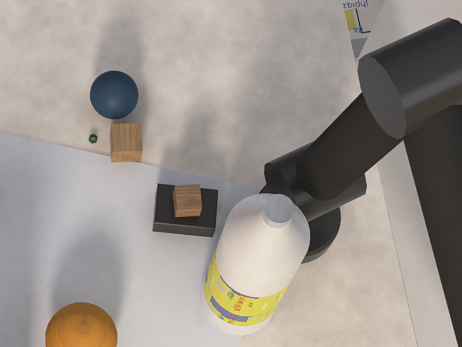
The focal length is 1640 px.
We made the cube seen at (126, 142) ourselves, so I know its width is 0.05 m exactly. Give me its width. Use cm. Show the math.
Actual span ~ 5.0 cm (as stated)
So the width is 5.0 cm.
